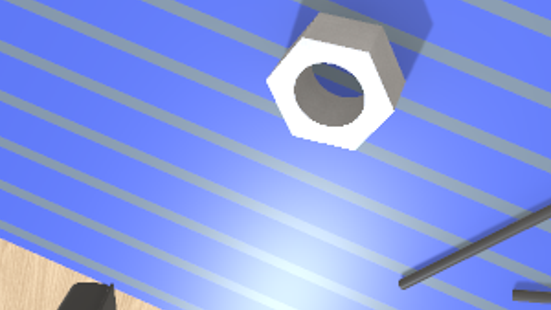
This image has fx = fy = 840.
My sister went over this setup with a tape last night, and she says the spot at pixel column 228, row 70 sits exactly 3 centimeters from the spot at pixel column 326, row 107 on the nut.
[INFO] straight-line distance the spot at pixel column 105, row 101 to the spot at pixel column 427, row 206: 9.6 centimeters
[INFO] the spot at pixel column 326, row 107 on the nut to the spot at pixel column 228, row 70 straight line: 3 centimeters
